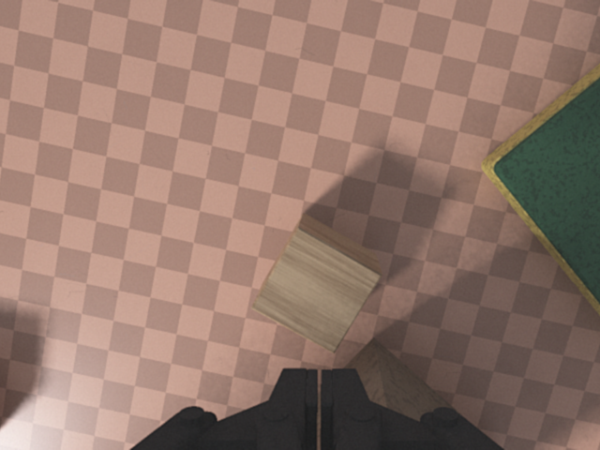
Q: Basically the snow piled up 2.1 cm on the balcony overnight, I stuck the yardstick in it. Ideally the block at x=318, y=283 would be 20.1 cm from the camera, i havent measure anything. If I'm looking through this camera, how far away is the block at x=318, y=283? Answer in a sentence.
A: The camera is 19.8 cm from the block at x=318, y=283.
